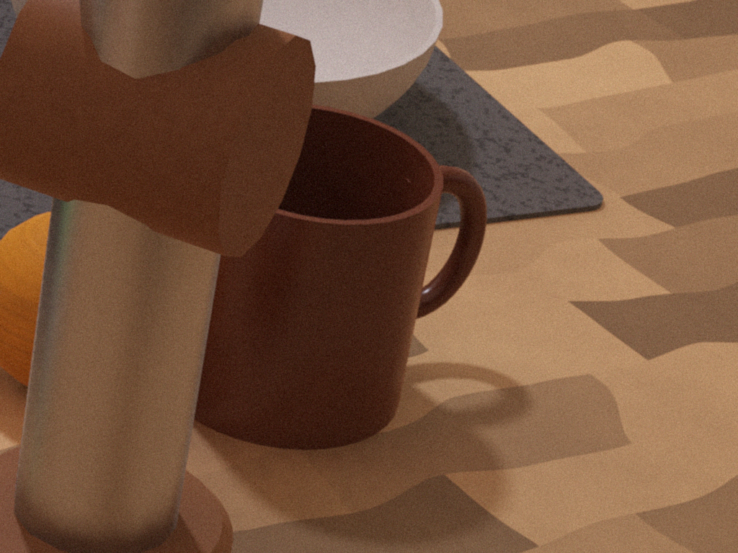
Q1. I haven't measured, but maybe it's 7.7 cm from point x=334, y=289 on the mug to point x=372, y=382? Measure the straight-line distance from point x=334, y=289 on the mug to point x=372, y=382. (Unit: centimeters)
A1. approximately 4.7cm

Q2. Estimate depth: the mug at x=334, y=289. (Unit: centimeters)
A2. approximately 98.4cm

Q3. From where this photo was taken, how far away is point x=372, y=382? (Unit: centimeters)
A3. approximately 101.4cm

